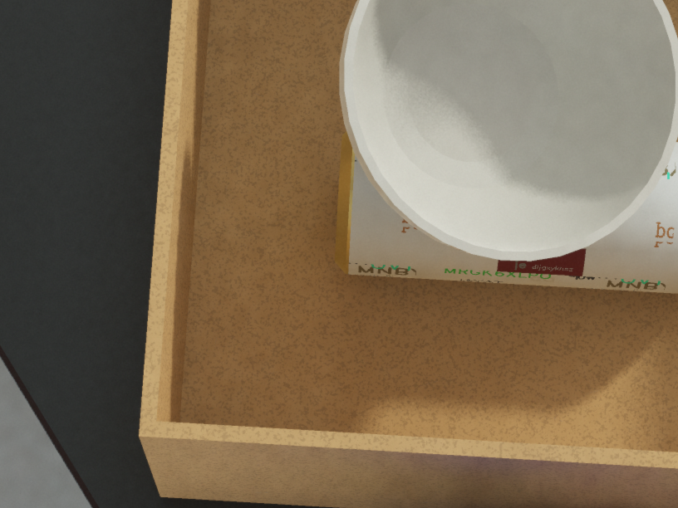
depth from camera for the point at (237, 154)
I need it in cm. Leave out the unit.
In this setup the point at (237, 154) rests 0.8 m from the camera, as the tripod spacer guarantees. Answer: 80
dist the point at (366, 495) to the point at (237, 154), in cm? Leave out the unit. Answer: 11.2
